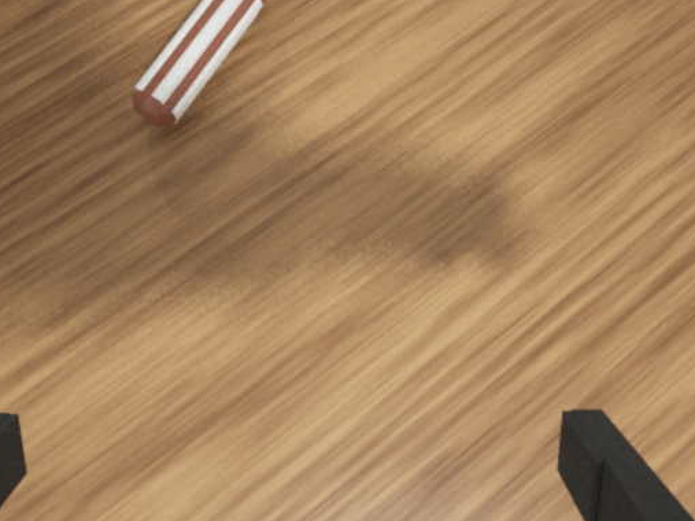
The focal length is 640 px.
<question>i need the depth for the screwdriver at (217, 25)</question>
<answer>23cm.</answer>
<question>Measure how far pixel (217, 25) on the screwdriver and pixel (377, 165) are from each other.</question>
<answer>8cm.</answer>
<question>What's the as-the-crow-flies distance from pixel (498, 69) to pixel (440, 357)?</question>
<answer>12cm.</answer>
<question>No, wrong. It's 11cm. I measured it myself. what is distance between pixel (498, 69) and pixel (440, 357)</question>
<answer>11cm.</answer>
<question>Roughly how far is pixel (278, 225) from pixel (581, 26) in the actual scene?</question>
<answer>14cm.</answer>
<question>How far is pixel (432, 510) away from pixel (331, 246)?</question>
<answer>9cm.</answer>
